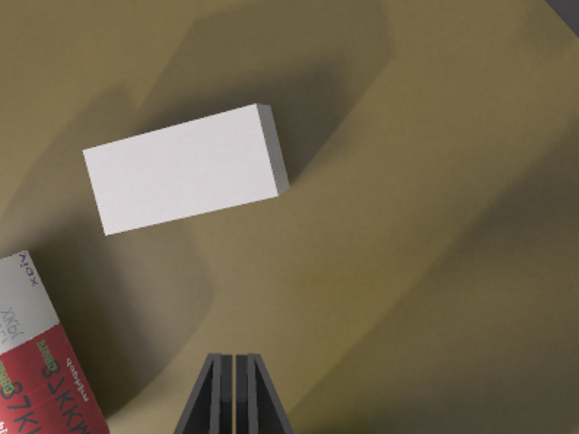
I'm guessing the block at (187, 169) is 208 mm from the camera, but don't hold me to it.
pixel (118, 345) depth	197 mm
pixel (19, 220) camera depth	195 mm
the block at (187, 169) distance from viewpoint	164 mm
